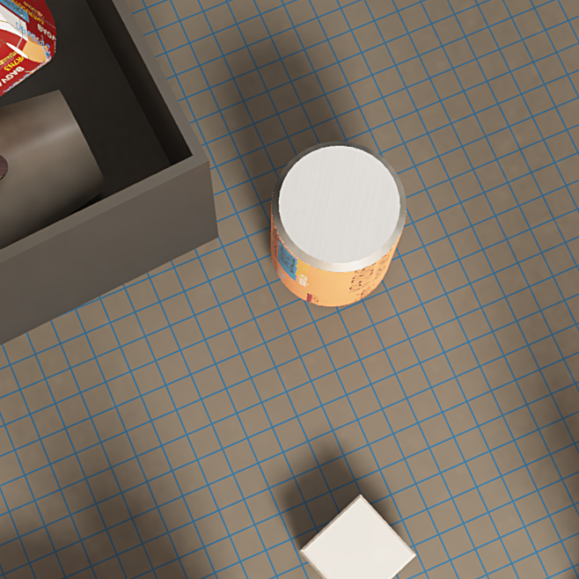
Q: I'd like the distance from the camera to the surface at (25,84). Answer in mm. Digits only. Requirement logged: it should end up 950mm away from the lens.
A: 942
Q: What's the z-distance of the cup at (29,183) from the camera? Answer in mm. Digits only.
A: 850
